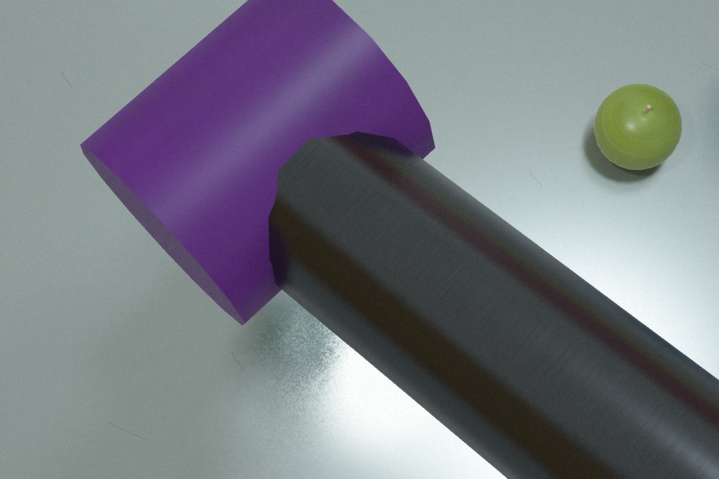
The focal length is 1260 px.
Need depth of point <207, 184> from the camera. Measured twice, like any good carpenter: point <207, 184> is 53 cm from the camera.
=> 53 cm
